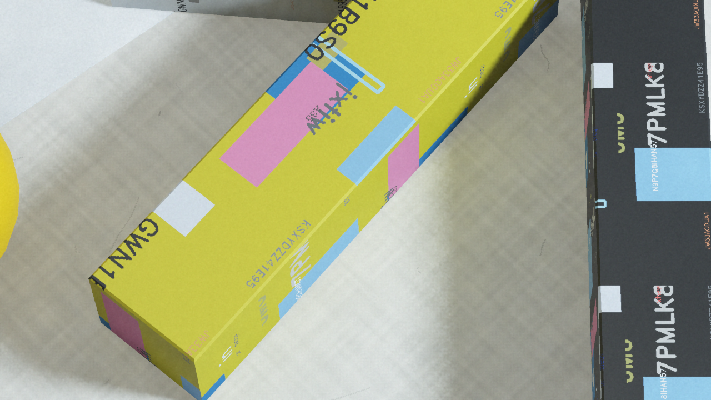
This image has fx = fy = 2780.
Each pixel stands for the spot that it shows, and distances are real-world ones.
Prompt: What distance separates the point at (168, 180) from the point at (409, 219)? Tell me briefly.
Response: About 83mm apart.

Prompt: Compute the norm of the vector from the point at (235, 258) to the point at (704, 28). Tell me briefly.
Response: Straight line: 172mm.

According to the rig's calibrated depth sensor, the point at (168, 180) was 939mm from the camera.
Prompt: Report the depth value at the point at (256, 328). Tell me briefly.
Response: 901mm from the camera.

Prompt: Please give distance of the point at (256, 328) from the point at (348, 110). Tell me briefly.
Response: It comes to 76mm.

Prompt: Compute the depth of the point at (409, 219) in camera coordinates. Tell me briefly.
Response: 931mm from the camera.

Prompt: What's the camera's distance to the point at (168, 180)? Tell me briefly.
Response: Using the given value, 939mm.

